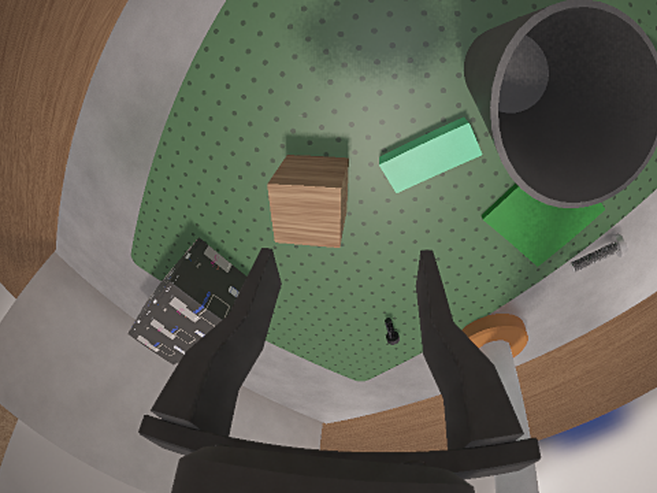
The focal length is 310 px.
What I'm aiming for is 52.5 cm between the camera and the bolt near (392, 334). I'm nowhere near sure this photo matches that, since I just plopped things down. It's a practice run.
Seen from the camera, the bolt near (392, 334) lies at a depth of 33.2 cm.
